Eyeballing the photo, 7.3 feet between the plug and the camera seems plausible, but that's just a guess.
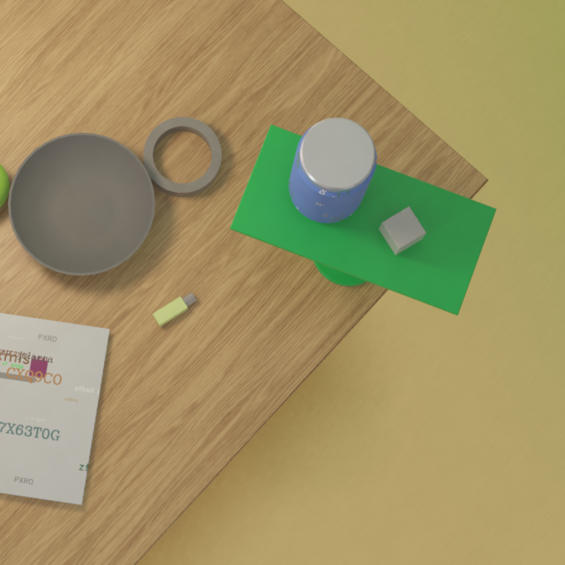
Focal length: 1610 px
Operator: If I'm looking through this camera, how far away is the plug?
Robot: 6.7 feet
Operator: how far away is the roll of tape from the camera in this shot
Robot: 6.8 feet
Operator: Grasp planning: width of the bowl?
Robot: 0.6 feet
